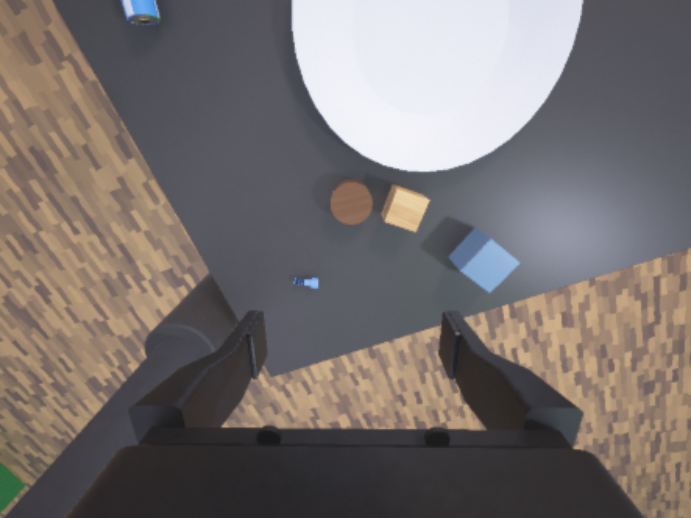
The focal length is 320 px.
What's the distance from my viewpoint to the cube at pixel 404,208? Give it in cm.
~32.4 cm.

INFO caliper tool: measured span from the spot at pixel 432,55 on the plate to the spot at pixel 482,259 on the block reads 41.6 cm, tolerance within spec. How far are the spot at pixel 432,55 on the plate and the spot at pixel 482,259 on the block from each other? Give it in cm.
41.6 cm.

